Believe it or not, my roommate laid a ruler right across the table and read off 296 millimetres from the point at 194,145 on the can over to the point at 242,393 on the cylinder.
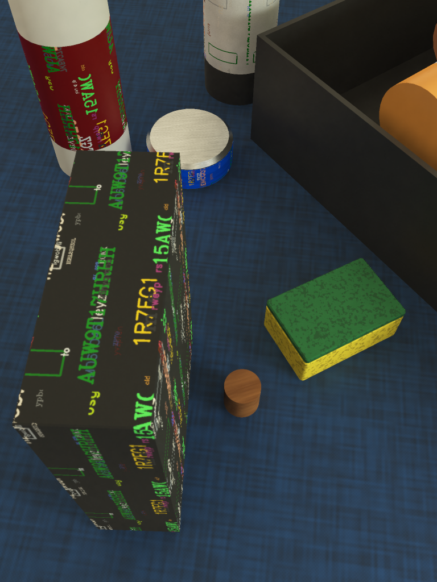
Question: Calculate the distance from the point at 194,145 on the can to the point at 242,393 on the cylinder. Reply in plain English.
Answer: Taking depth into account, the point at 194,145 on the can and the point at 242,393 on the cylinder are 296 millimetres apart.

